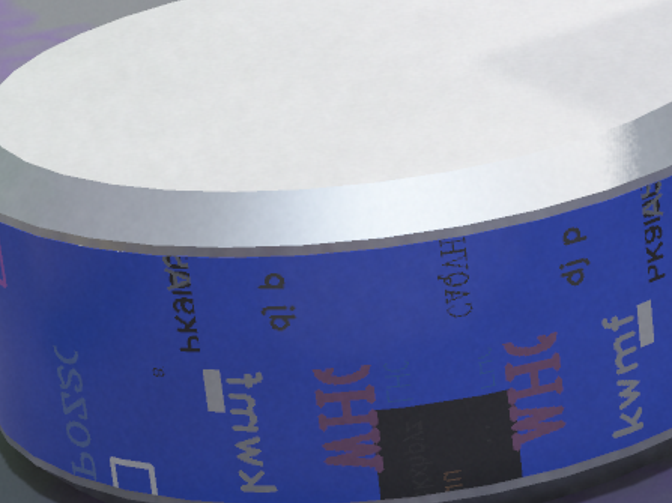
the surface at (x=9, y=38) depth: 50 cm
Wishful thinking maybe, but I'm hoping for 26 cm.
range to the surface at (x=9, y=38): 50 cm
